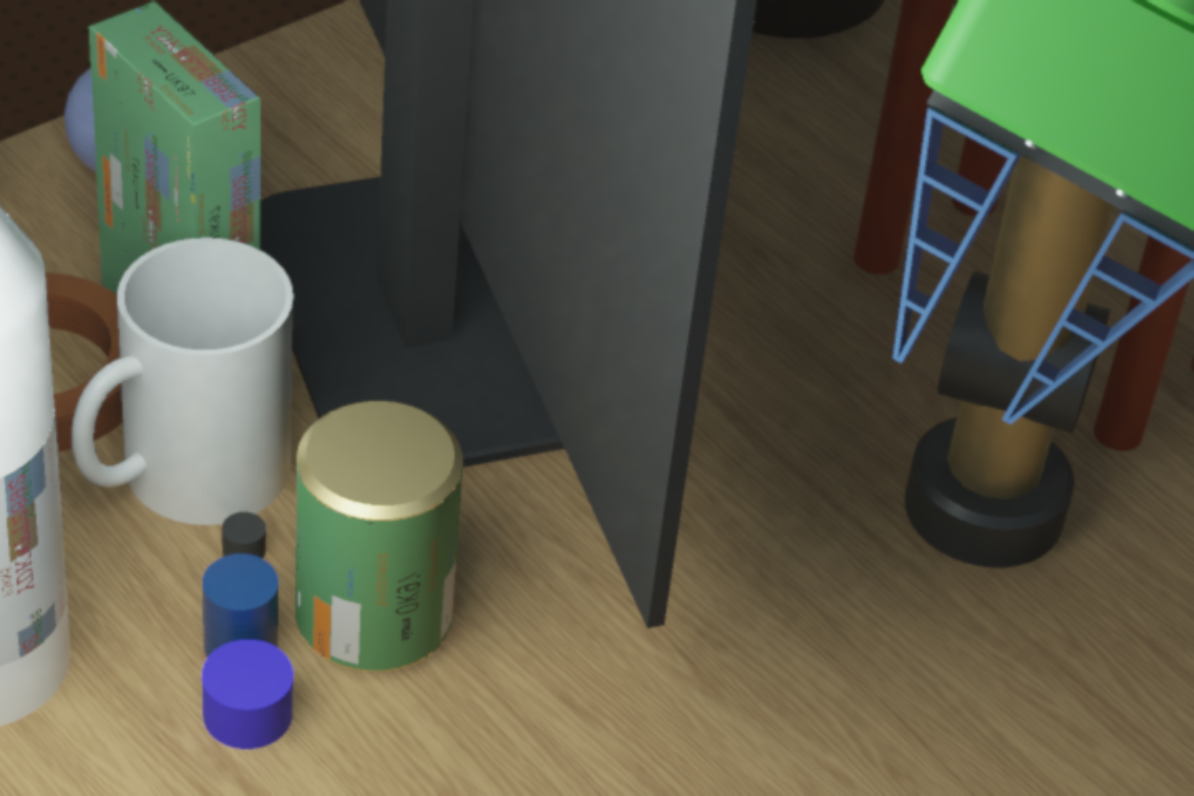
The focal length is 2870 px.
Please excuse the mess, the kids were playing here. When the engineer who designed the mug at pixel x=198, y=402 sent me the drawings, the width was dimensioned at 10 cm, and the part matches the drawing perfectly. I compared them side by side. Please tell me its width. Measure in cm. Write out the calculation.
Physical size ≈ 10.0 cm (given)
There's nothing to calculate: the width is 10.0 cm.
